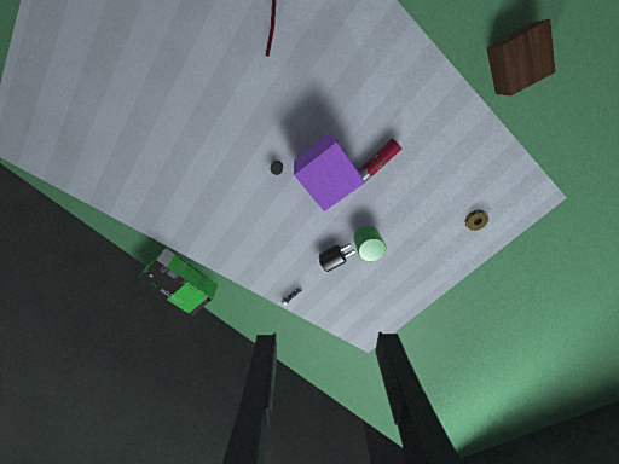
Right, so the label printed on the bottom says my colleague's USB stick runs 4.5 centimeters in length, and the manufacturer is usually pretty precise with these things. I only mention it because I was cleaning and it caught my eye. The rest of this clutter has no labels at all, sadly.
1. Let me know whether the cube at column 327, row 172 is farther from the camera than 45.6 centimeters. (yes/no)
No
